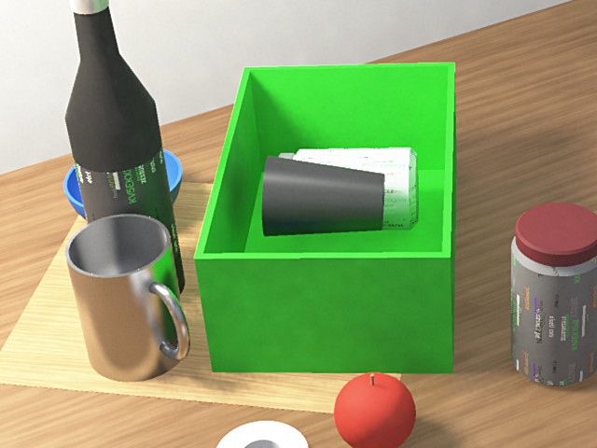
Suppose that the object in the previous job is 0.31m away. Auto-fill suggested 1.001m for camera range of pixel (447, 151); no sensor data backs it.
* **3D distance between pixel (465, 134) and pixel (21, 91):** 0.526m
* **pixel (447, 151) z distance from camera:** 1.196m
